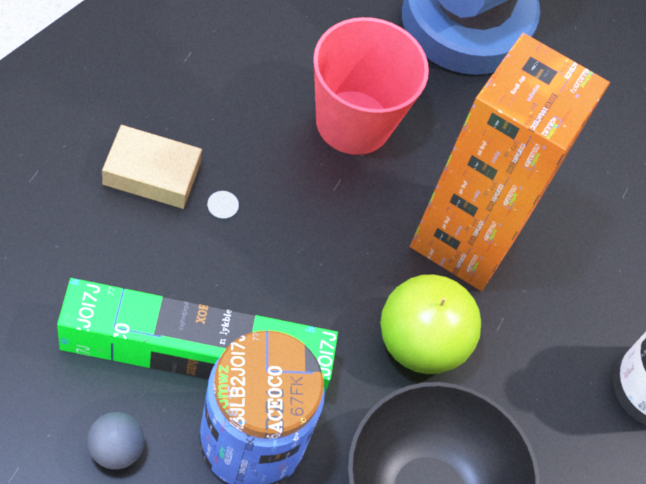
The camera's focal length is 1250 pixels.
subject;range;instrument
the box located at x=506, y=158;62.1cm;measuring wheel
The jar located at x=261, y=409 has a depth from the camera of 57.9cm.
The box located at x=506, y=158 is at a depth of 62.1cm.
